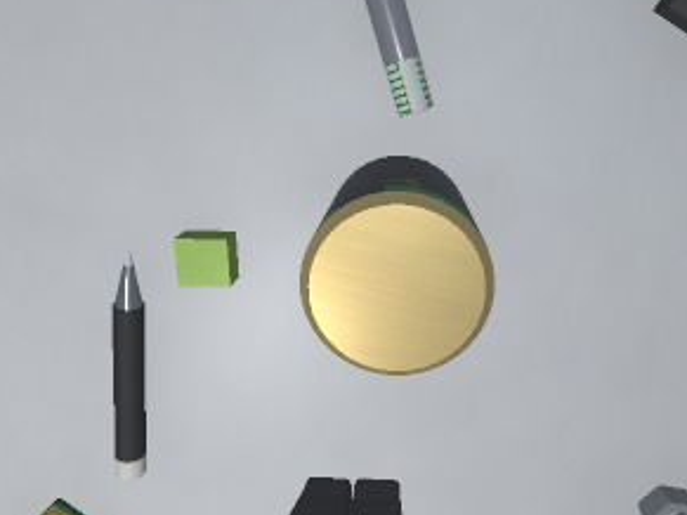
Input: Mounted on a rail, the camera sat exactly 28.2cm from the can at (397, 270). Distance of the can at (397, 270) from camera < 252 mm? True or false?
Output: false
